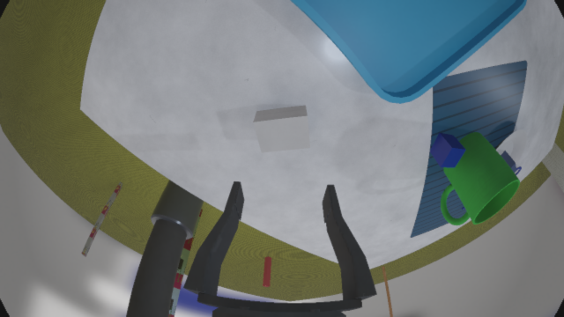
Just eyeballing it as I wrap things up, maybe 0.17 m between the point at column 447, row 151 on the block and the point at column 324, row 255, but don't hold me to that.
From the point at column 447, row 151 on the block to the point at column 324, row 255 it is 0.35 m.
